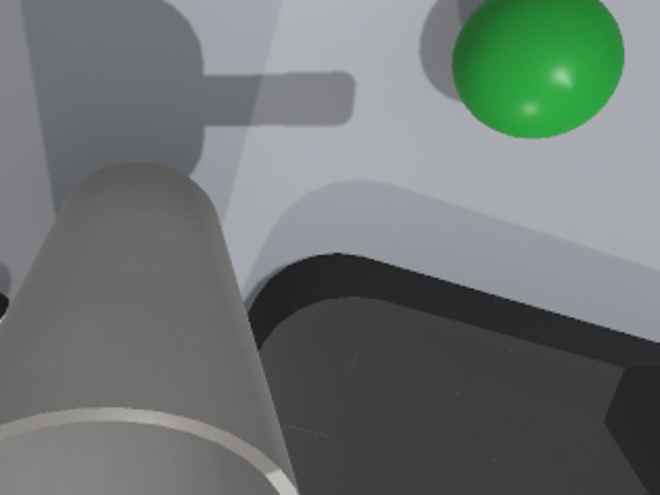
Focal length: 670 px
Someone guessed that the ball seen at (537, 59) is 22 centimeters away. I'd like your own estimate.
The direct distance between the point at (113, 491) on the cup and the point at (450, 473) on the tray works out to 16.8 centimeters.
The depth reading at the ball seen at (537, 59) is 15.8 centimeters.
